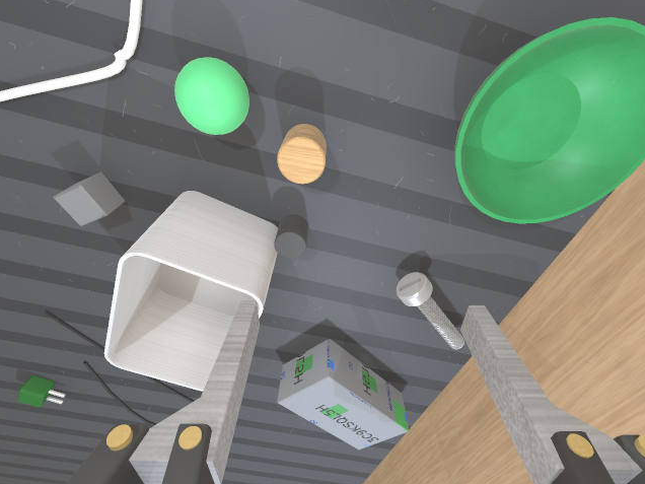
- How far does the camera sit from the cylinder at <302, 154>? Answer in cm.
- Approximately 19.5 cm.
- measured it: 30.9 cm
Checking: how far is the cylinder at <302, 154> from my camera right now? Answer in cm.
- The depth is 30.9 cm.
